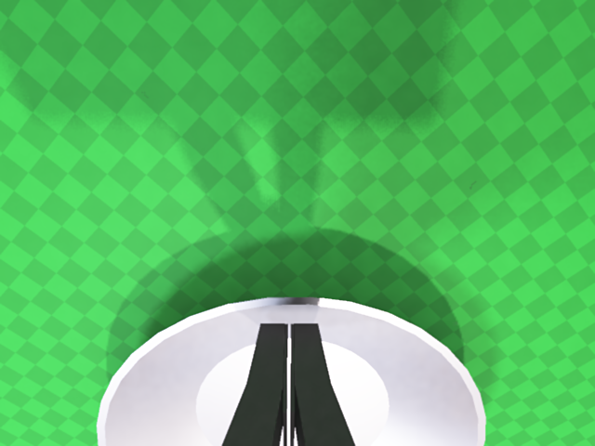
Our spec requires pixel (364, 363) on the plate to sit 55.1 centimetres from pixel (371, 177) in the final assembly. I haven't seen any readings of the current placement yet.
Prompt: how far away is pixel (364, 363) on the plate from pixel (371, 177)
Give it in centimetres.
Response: About 8.4cm.

